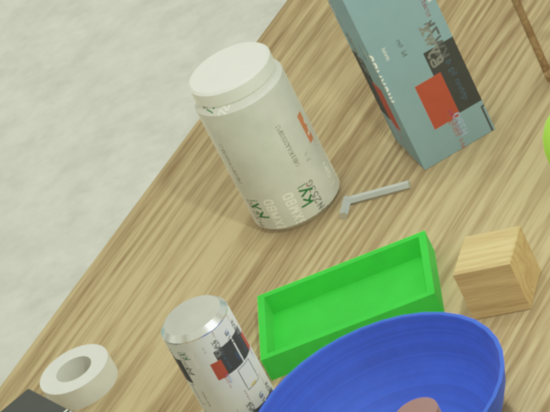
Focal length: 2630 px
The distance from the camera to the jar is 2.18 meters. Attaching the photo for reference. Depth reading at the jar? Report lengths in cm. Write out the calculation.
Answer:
Distance from the camera = 218.0 cm (from the question)
Answer: 218.0 cm
